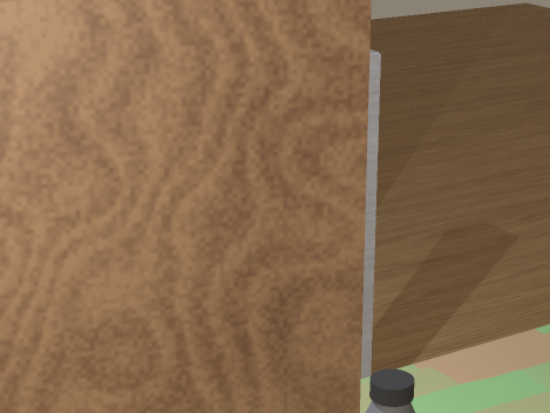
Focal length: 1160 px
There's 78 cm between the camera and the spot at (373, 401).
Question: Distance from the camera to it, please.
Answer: The camera is 78 cm from the spot at (373, 401).

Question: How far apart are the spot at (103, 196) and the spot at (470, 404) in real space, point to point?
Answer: It comes to 74.6 cm.

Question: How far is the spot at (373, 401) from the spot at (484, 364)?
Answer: I get 39.7 cm.

